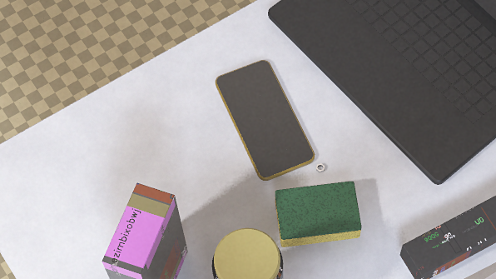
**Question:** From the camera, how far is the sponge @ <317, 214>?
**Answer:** Seen from the camera, the sponge @ <317, 214> lies at a depth of 1.31 m.

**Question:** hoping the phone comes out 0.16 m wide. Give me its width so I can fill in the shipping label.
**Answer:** In reality, the phone is 0.08 m wide.

